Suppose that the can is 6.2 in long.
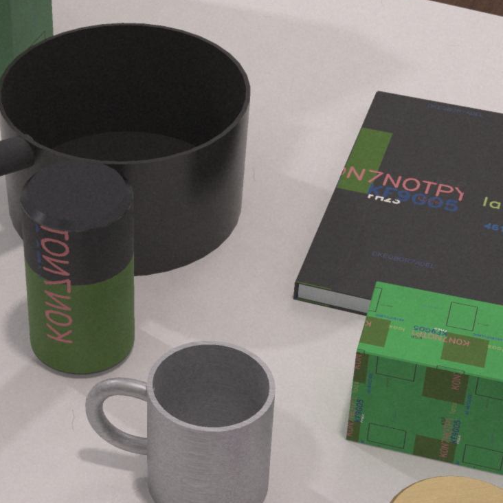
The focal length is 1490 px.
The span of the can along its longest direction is 6.2 in.
